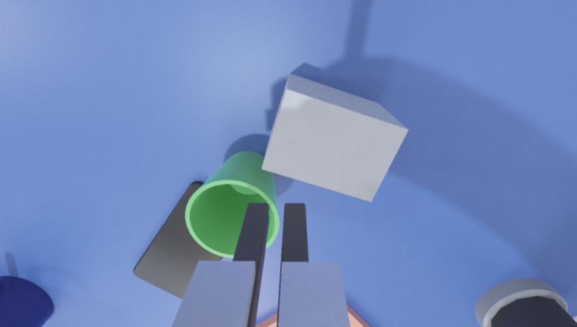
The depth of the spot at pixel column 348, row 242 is 31.5cm.
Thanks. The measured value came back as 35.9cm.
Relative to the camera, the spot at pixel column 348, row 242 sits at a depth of 35.9cm.
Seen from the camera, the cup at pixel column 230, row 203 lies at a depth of 30.8cm.
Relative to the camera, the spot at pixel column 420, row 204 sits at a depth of 33.4cm.
